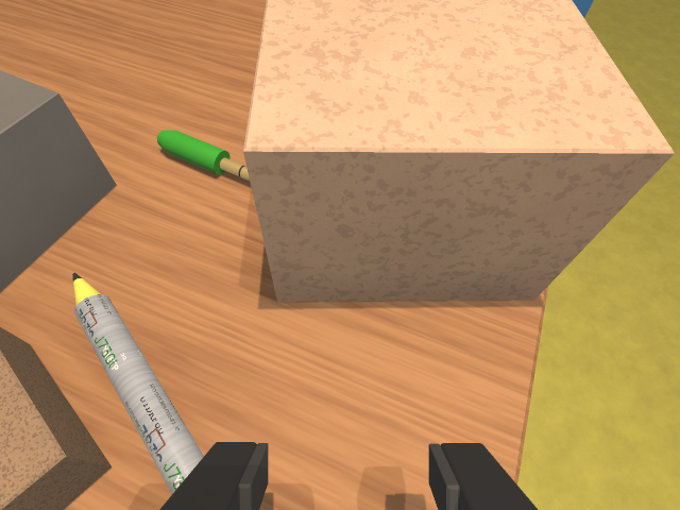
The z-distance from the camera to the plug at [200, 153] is 20.7cm.
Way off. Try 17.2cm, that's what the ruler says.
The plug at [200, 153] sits 17.2cm from the camera.
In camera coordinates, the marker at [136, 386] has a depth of 11.8cm.
